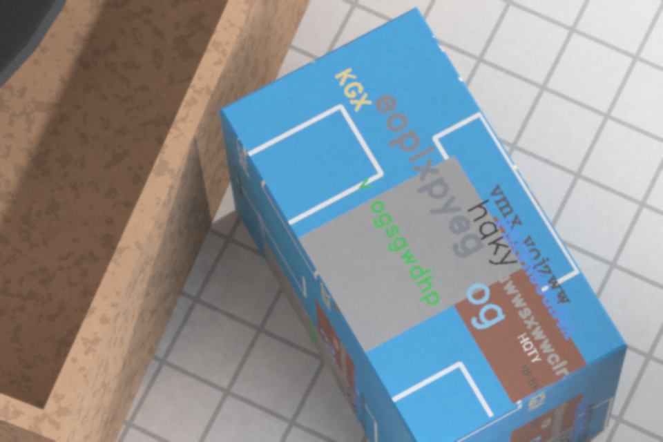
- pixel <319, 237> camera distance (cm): 76.9
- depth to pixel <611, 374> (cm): 77.7
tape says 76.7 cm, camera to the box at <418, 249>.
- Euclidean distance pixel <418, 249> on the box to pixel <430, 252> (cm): 0.3
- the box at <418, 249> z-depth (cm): 76.7
